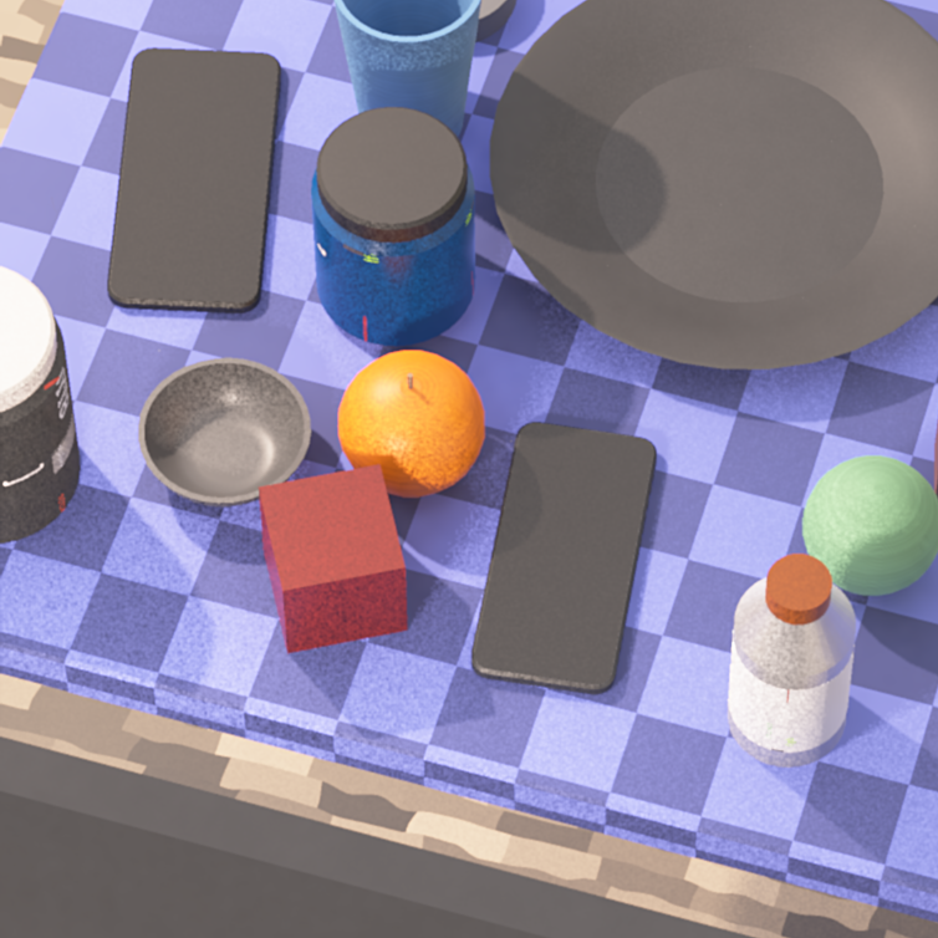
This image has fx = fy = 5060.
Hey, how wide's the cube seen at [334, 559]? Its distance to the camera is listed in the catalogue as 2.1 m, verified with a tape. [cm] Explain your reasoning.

Distance ≈ 210.0 cm (given)
Edges: (268, 571), (399, 546)
Size in the image = √((399 - 268)² + (571 - 546)²) = 133 px
True size = distance · size in the image / focal length = 210.0 · 133 / 5060 = 5.5 cm
